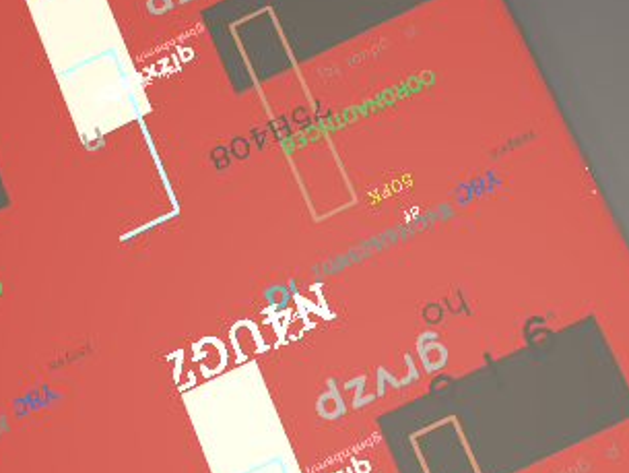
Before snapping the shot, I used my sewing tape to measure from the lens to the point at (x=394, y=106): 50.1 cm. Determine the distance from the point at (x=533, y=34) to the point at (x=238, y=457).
~11.7 cm

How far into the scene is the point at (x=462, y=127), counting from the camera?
~49.5 cm

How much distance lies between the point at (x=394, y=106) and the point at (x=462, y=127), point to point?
~1.7 cm

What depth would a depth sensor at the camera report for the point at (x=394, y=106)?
50.1 cm

